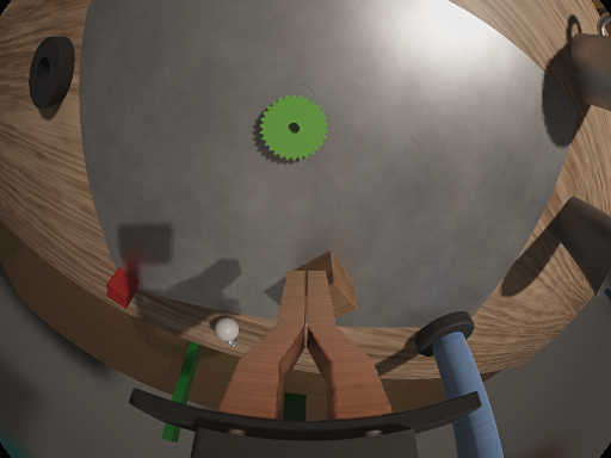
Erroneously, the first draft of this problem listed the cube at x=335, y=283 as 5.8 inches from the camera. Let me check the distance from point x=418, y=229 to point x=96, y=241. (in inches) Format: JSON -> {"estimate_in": 13.4}
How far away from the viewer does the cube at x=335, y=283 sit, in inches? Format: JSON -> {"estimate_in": 6.4}
